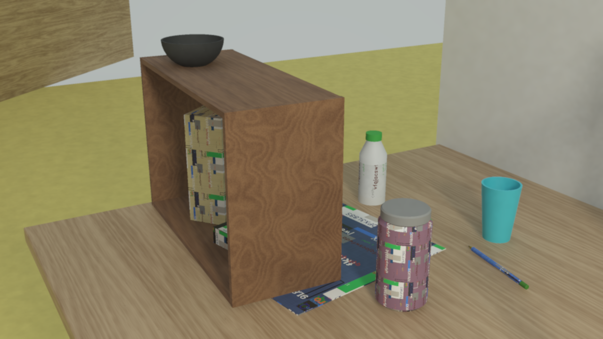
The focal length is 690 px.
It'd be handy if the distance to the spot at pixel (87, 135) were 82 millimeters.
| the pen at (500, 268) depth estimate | 1047 millimeters |
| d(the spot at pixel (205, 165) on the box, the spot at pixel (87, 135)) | 3024 millimeters |
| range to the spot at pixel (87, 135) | 3976 millimeters |
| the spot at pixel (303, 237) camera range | 967 millimeters |
